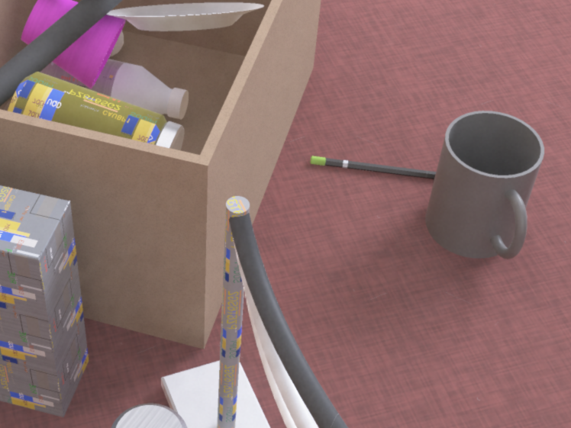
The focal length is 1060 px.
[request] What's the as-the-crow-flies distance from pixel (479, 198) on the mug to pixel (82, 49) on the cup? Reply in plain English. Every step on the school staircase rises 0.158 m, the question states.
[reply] Roughly 0.388 m in a straight line.
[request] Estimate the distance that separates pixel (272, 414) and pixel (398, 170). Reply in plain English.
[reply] Somewhere around 0.311 m.
